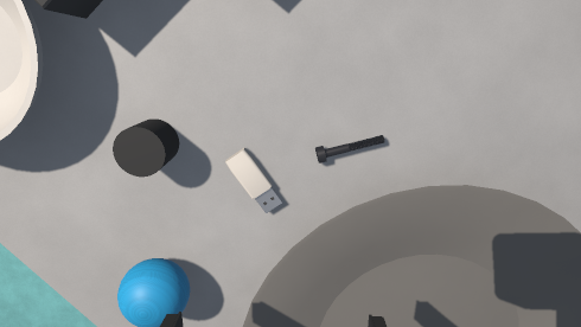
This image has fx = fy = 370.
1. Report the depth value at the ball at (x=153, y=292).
~0.195 metres
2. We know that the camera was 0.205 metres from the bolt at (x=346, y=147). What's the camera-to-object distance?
0.205 metres
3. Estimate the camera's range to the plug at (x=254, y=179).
~0.208 metres
